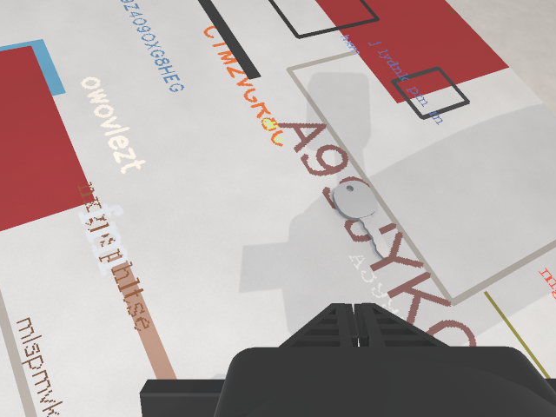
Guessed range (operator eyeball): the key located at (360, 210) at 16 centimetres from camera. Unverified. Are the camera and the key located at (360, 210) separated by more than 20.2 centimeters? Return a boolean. True
